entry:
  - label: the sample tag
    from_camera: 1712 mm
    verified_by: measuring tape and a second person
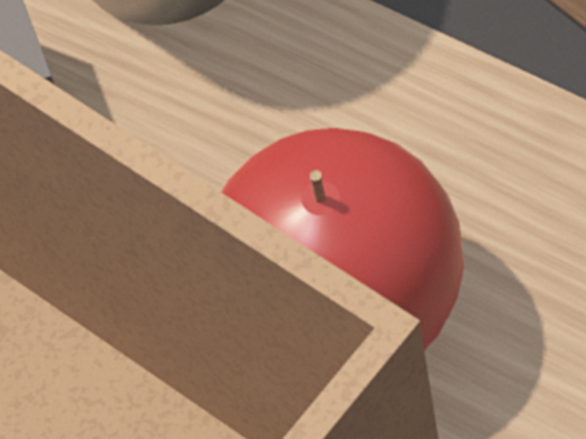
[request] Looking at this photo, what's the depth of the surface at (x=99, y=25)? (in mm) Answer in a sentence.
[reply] The camera sees the surface at (x=99, y=25) at a depth of 660 mm.
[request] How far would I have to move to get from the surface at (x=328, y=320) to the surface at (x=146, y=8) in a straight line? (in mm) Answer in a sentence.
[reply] The surface at (x=328, y=320) and the surface at (x=146, y=8) are 183 mm apart.
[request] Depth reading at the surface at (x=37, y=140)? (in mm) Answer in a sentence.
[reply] The surface at (x=37, y=140) is at a depth of 523 mm.
